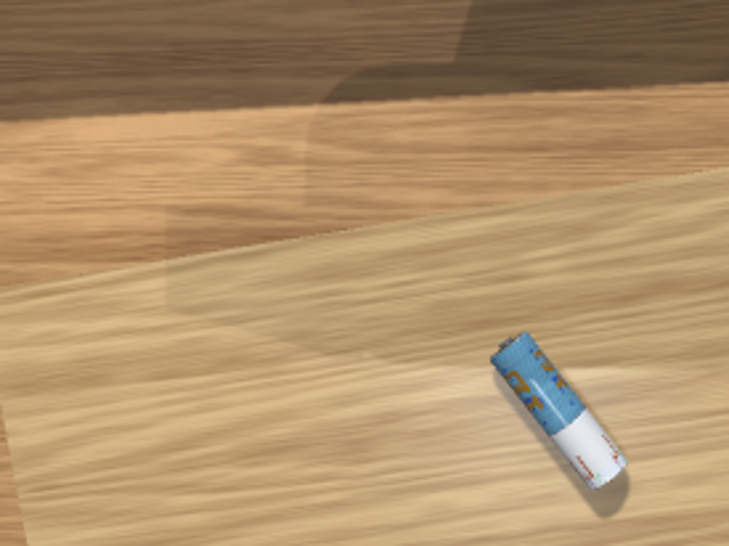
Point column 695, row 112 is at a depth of 324 millimetres.
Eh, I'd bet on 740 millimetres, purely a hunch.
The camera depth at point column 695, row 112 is 324 millimetres.
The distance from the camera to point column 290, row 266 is 347 millimetres.
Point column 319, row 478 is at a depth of 348 millimetres.
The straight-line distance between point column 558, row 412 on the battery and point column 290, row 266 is 94 millimetres.
